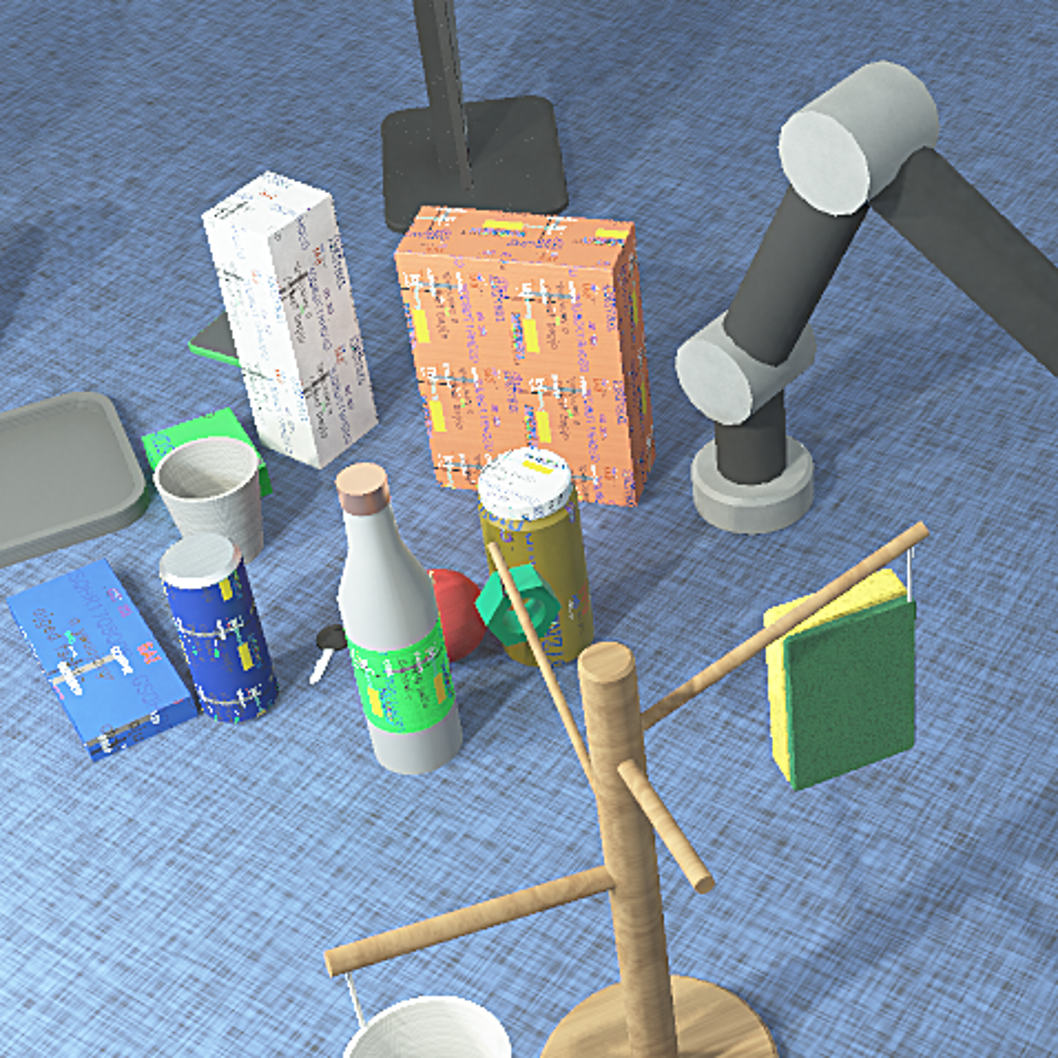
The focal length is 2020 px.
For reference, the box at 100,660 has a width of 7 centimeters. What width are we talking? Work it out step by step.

True size: about 7.0 cm, as given
There's nothing to calculate: the width is 7.0 cm.
